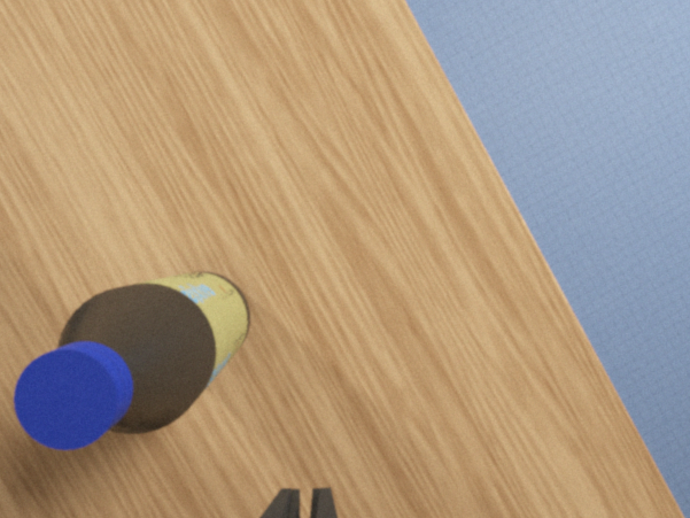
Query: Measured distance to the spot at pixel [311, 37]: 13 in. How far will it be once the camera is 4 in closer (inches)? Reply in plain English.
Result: That would be 9 in.
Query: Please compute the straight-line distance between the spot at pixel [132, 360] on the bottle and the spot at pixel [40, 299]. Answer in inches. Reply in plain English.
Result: It comes to 7.6 in.
